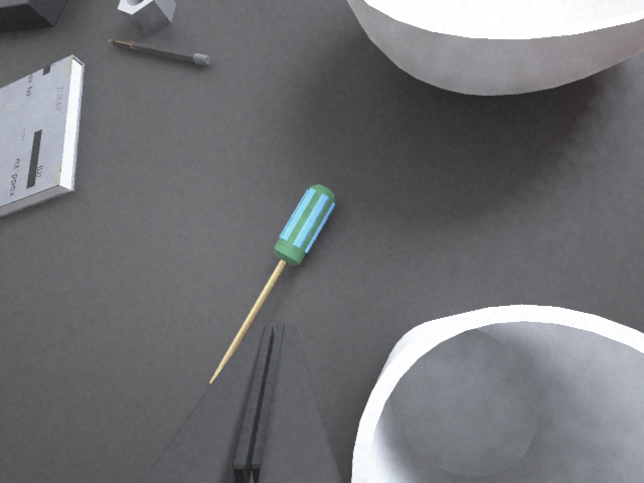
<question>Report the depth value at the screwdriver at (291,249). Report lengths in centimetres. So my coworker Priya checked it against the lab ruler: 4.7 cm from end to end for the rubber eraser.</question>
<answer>15.8 cm from the camera.</answer>
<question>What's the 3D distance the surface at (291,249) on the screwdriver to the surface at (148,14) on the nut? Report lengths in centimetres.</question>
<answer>Around 25.6 cm, point to point.</answer>
